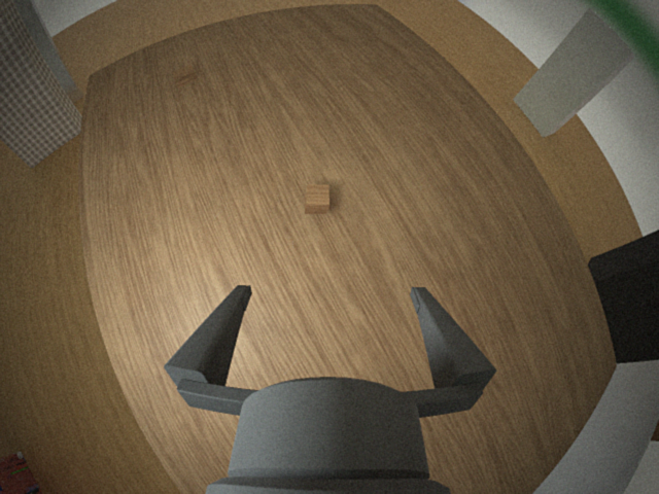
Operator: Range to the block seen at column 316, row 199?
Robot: 0.374 meters
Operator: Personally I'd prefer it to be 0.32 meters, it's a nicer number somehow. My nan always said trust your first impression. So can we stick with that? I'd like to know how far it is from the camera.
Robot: 0.374 meters
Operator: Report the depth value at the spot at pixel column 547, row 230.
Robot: 0.481 meters
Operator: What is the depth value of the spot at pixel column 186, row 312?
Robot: 0.331 meters
